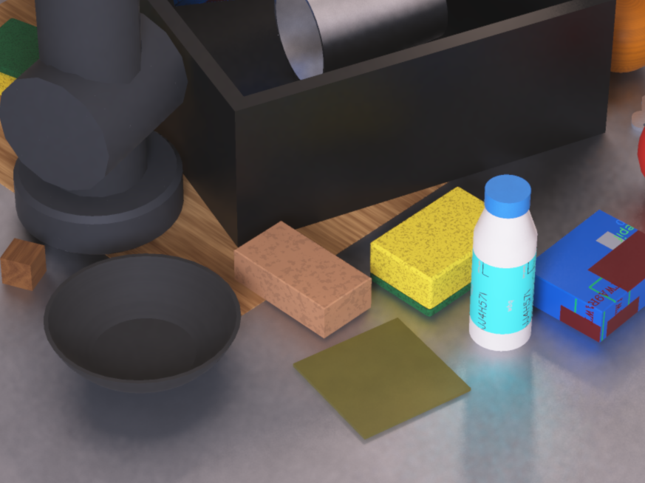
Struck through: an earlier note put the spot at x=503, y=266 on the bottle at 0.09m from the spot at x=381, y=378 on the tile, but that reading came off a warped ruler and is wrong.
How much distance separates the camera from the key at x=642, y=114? The distance between the lens and the key at x=642, y=114 is 2.16m.
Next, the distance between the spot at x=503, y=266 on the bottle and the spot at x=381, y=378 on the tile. Measured point to point, the spot at x=503, y=266 on the bottle and the spot at x=381, y=378 on the tile are 0.11m apart.
